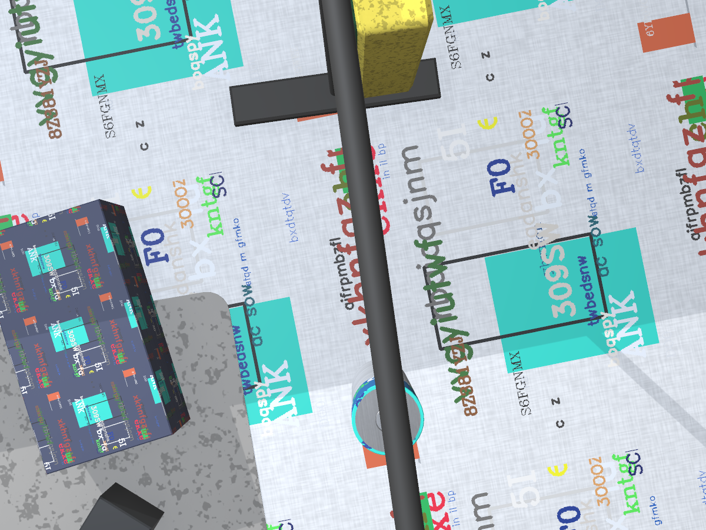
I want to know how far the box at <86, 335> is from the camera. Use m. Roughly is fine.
Around 0.61 metres
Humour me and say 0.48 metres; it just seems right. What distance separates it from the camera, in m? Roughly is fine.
Around 0.61 metres
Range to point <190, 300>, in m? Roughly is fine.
Around 0.68 metres
